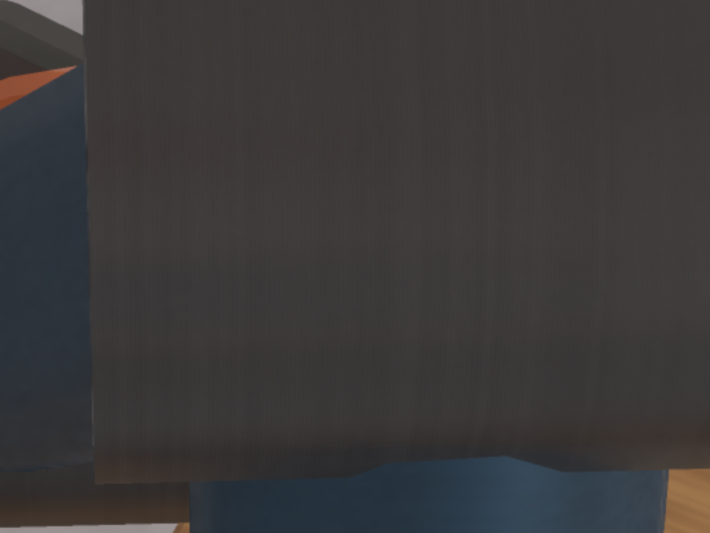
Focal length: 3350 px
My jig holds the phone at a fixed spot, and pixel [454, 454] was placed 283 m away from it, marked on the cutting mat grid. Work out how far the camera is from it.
It looks closer to 283 mm, so I'd double-check that 283 m.
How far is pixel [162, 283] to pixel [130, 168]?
approximately 10 mm
